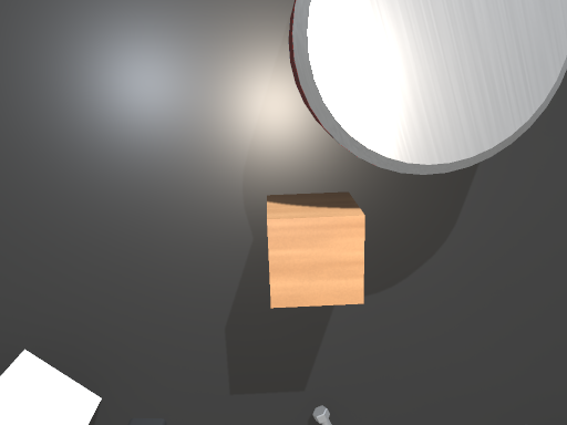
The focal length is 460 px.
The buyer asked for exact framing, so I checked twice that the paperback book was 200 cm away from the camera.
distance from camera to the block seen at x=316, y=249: 15.3 cm
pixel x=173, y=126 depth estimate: 17.1 cm
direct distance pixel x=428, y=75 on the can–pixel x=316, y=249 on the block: 6.4 cm
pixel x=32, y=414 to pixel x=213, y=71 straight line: 14.6 cm
